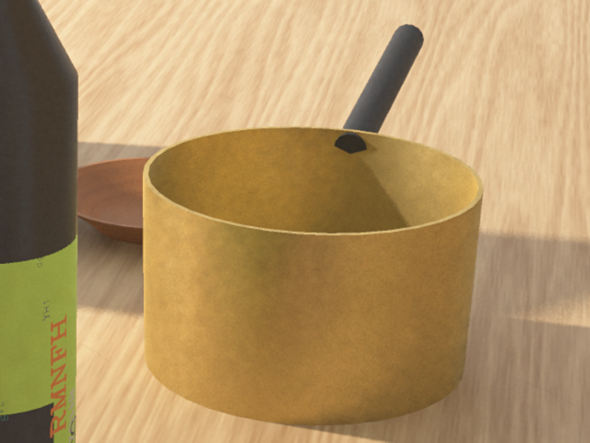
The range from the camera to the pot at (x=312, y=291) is 111.3 centimetres.
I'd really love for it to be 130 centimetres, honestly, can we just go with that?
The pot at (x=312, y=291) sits 111.3 centimetres from the camera.
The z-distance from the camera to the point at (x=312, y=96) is 176.7 centimetres.
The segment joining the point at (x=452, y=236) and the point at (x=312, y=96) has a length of 63.9 centimetres.
